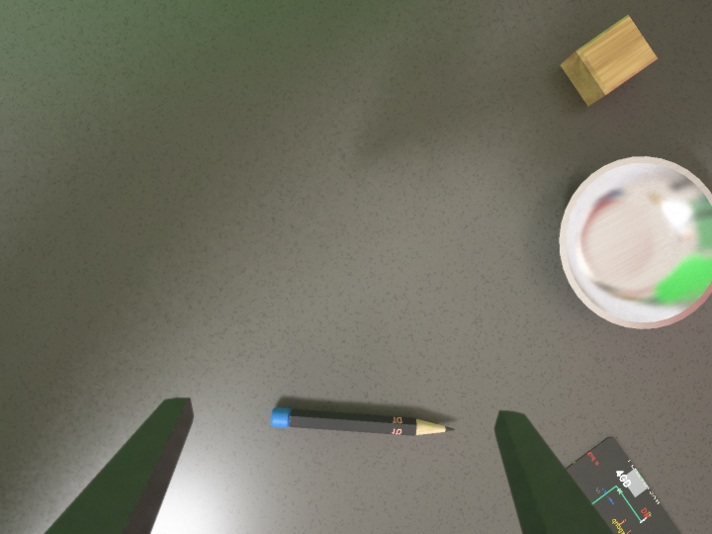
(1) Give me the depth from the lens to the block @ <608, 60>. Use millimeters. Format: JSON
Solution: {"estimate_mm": 209}
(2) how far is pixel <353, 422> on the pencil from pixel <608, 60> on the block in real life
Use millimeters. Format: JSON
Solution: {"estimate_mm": 206}
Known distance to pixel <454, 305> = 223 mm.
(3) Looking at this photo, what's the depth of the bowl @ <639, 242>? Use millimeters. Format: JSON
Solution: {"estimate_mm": 223}
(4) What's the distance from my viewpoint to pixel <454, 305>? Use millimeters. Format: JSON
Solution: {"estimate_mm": 223}
